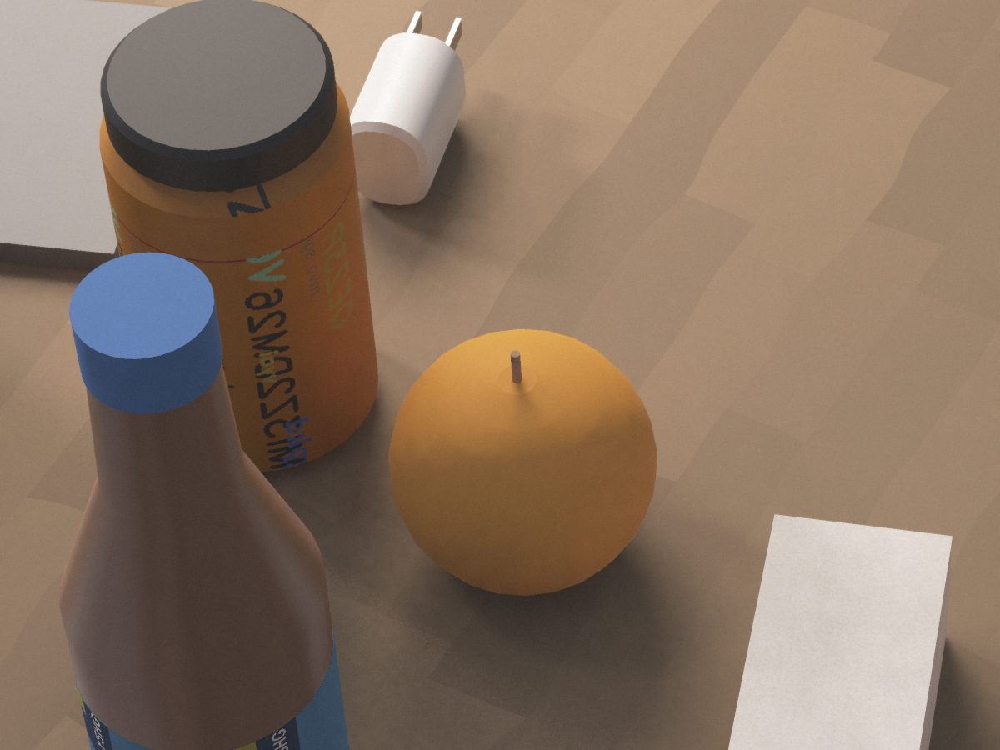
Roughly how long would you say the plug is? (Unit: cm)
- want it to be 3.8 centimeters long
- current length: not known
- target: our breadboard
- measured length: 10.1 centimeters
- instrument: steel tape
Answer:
5.2 centimeters
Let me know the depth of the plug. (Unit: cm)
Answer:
107.6 centimeters
